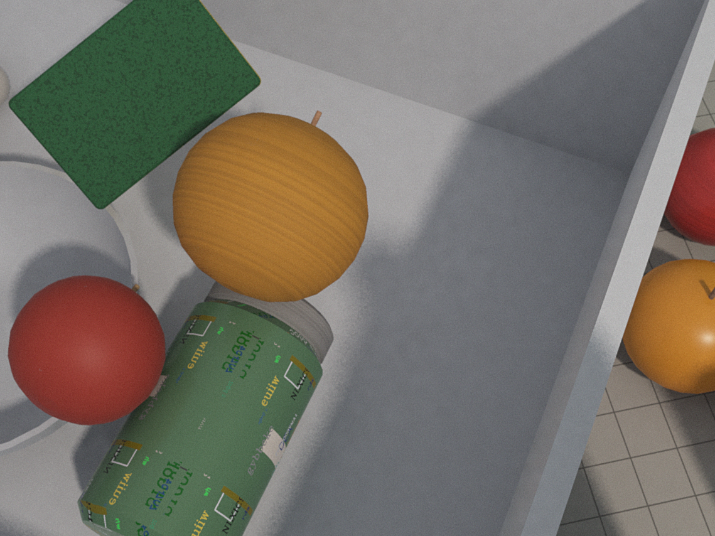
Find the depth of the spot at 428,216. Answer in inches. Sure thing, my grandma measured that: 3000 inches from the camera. That 3000 inches doesn't fit this picture. I'd estimate 20.1 inches.
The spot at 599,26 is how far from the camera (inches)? 17.4 inches
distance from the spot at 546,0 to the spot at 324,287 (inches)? 7.4 inches
